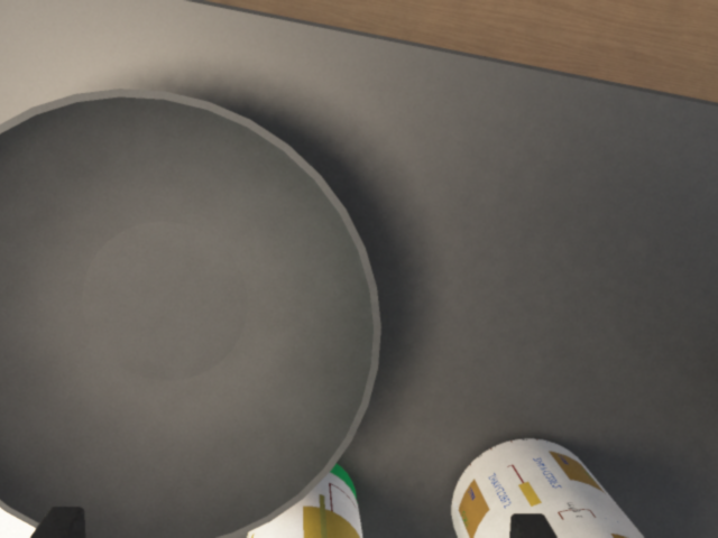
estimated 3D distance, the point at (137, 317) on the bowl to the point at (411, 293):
13 cm.
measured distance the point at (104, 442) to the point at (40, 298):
7 cm.
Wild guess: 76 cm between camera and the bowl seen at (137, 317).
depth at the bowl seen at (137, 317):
34 cm.
